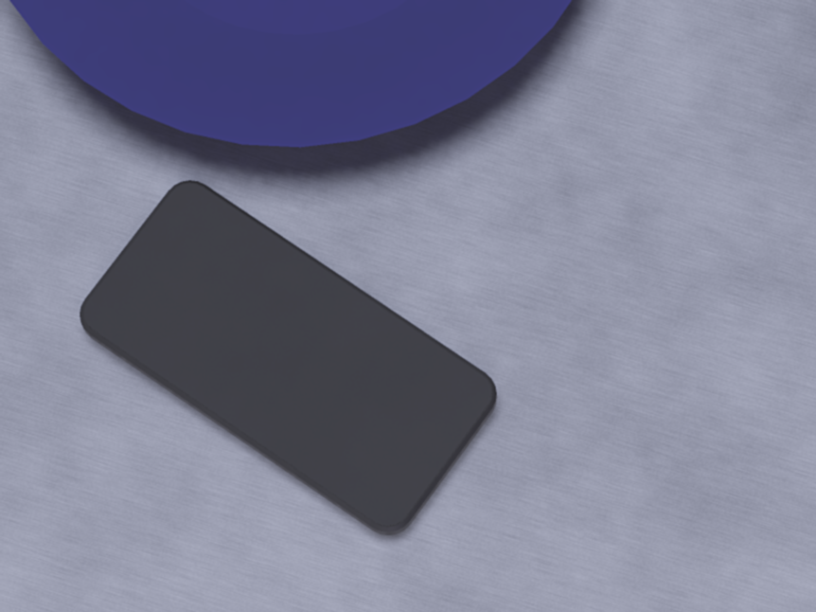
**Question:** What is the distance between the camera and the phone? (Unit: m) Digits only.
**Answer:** 1.4

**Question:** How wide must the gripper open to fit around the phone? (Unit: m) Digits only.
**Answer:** 0.07

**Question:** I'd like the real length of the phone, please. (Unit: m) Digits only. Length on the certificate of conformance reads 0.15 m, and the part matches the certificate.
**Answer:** 0.15

